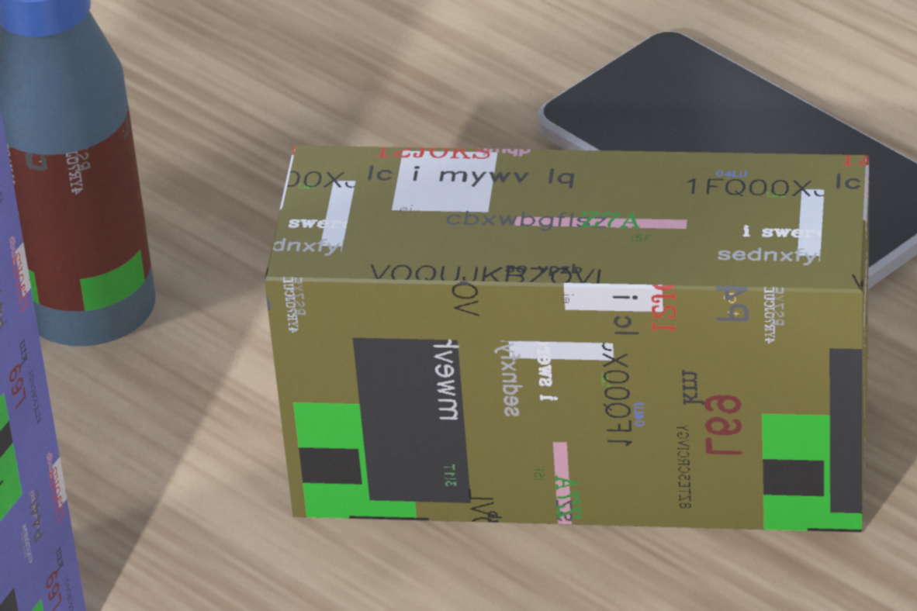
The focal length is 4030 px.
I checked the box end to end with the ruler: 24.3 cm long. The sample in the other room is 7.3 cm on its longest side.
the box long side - 24.3 cm
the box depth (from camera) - 163.5 cm
